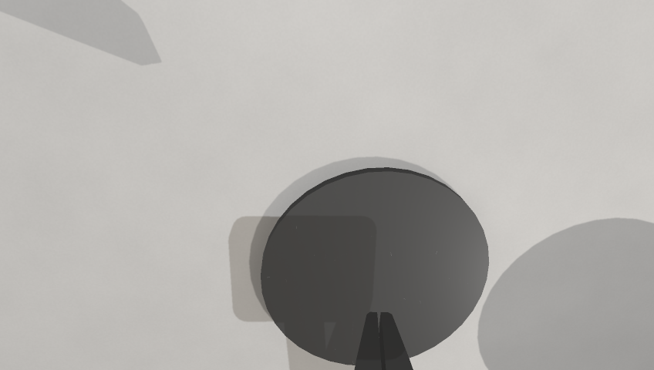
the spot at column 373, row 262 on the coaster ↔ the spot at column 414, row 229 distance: 0.8 inches
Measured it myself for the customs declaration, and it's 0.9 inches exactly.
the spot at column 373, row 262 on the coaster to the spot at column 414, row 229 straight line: 0.9 inches
